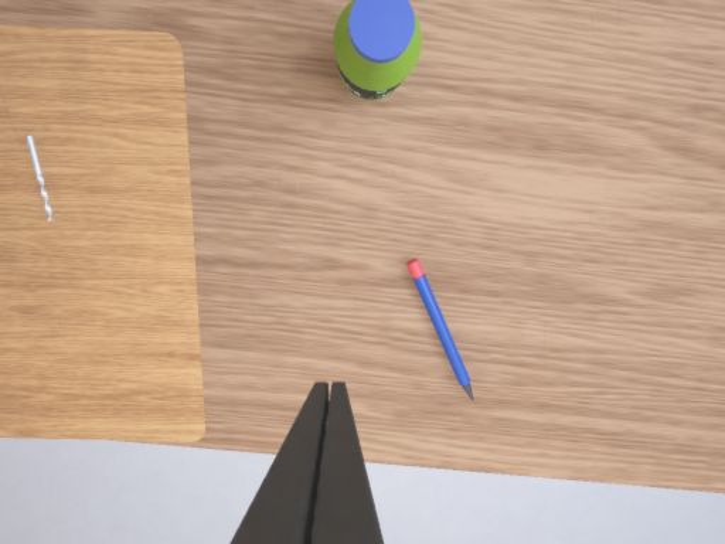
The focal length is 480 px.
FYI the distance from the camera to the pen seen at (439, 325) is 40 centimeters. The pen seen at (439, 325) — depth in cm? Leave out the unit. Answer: 40
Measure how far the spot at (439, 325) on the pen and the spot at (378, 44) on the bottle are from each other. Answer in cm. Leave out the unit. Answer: 23.9
